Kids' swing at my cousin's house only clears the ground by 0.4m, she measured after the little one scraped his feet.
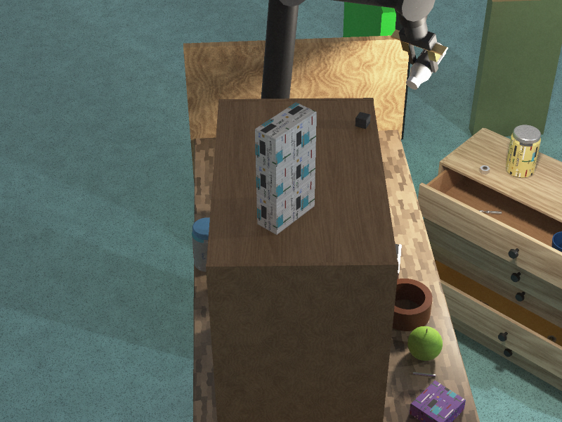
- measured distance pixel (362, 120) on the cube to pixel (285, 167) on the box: 0.3m
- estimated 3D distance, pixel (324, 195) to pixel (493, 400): 1.7m
